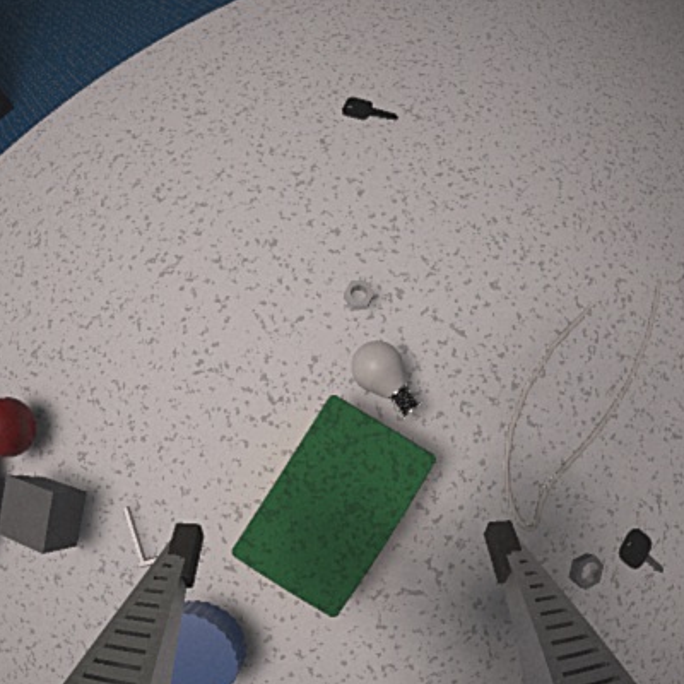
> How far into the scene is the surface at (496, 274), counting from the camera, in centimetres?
28.8 cm
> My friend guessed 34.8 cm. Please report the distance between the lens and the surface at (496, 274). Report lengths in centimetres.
28.8 cm
